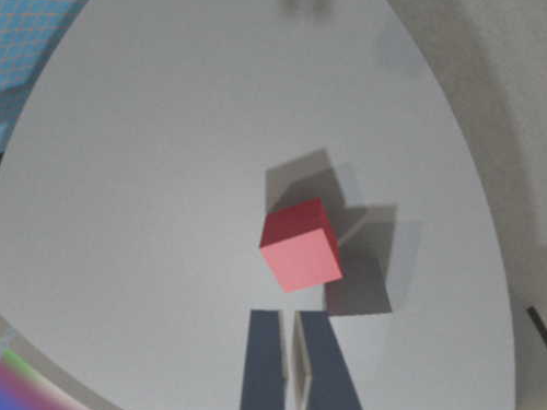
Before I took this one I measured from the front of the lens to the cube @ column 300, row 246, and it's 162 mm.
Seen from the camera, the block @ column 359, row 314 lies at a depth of 163 mm.
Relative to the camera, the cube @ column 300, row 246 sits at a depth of 162 mm.
